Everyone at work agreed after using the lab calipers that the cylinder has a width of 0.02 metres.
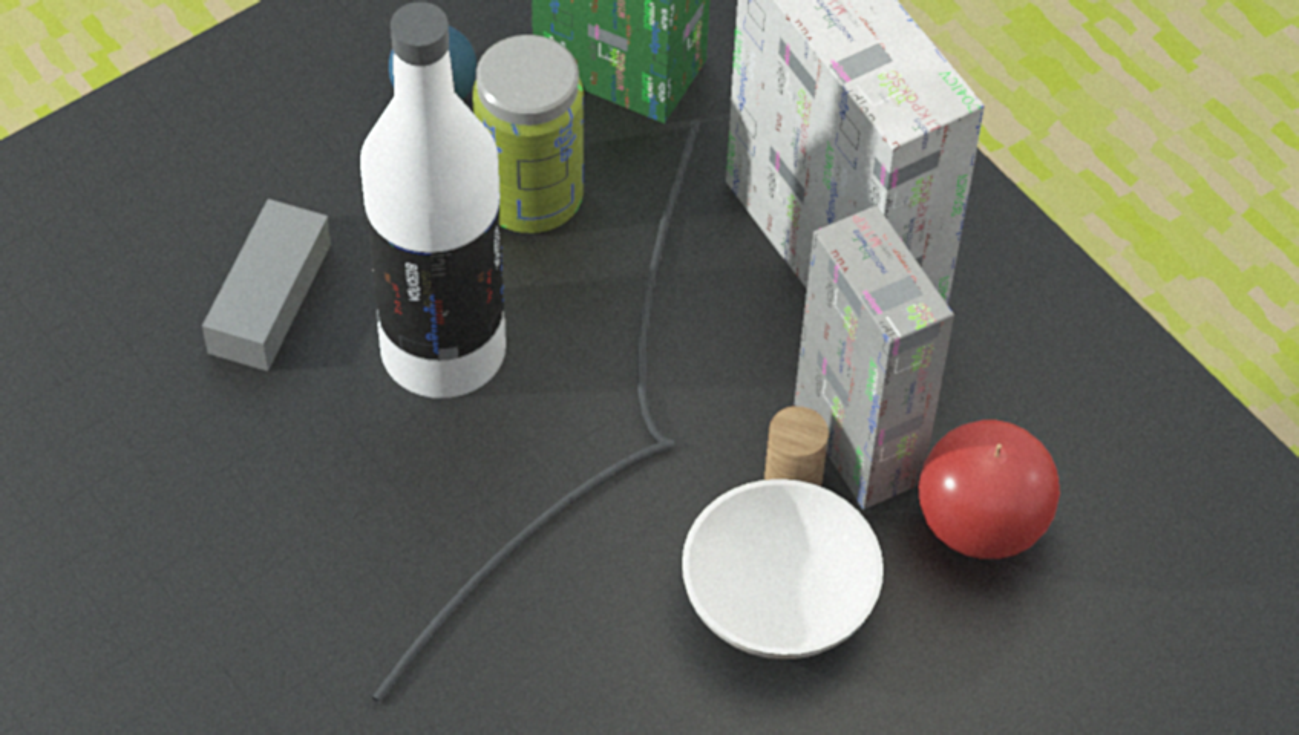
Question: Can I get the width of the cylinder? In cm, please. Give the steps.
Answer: True size ≈ 2.0 cm (your figure)
So the width is 2.0 cm.
